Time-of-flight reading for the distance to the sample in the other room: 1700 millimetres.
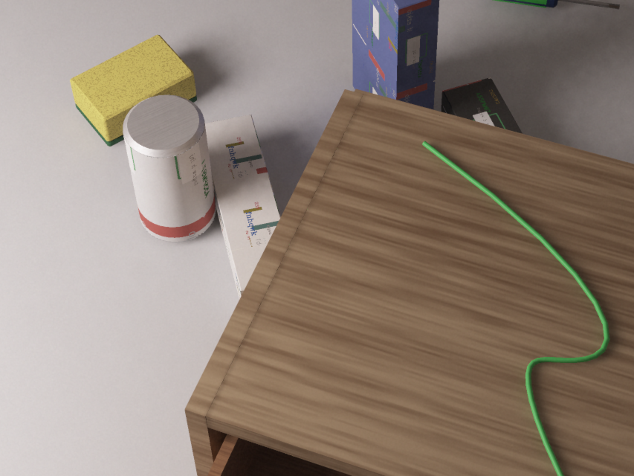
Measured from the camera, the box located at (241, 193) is 1279 millimetres away.
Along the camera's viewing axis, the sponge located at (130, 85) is 1354 millimetres out.
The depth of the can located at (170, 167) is 1211 millimetres.
